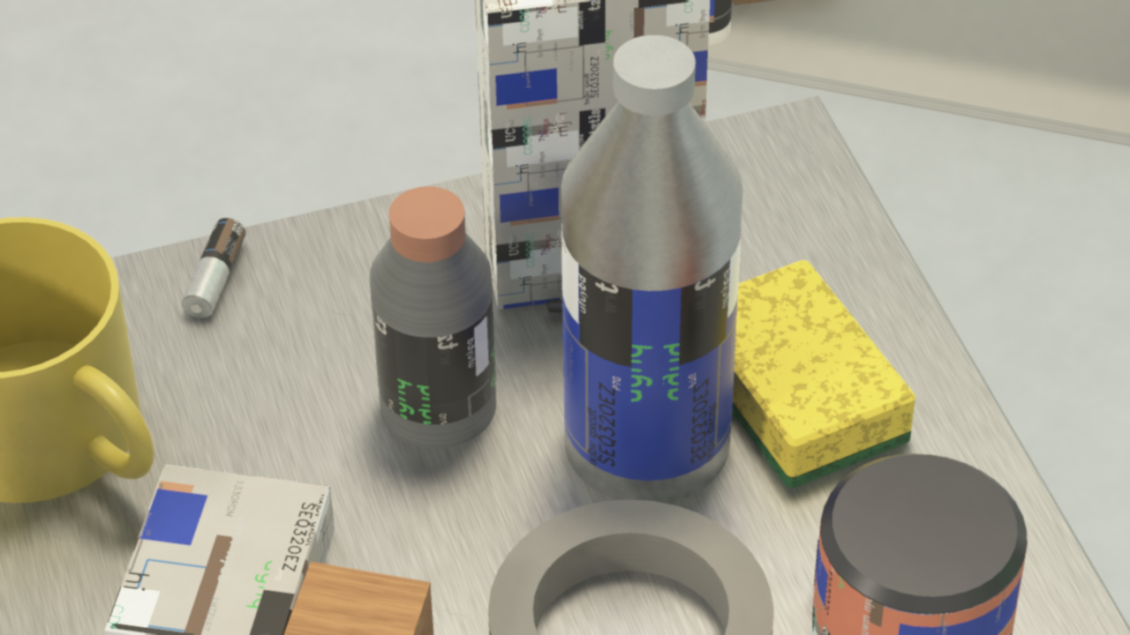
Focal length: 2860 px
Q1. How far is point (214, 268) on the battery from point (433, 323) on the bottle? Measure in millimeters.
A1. Just about 151mm.

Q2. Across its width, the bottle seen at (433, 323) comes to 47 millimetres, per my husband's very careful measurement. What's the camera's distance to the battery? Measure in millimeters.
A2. The depth is 1211mm.

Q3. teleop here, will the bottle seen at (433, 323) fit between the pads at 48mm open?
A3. yep

